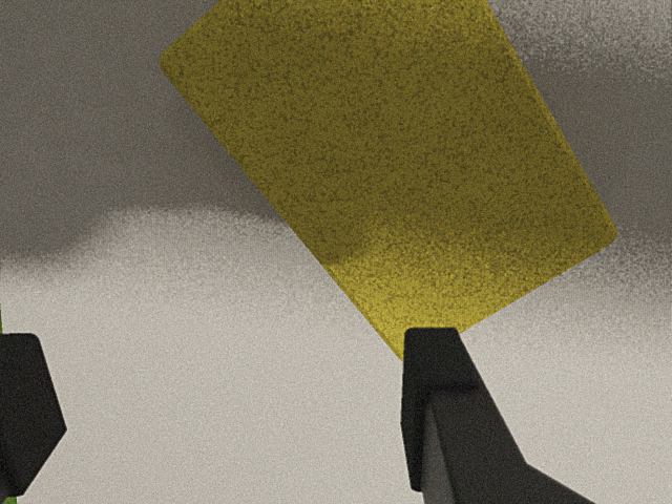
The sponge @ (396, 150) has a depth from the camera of 13 cm.
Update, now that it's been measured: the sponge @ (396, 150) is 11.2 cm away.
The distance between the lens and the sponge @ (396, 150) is 11.2 cm.
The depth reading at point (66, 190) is 13.9 cm.
